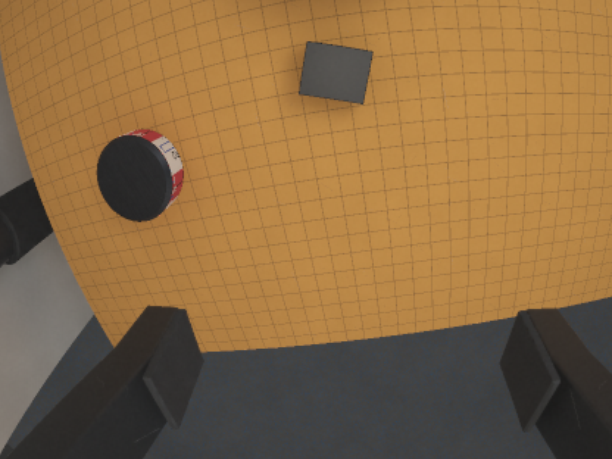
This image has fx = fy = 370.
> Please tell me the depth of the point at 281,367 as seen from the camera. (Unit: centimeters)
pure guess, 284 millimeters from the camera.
172 centimeters
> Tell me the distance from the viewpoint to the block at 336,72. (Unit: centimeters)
27.1 centimeters
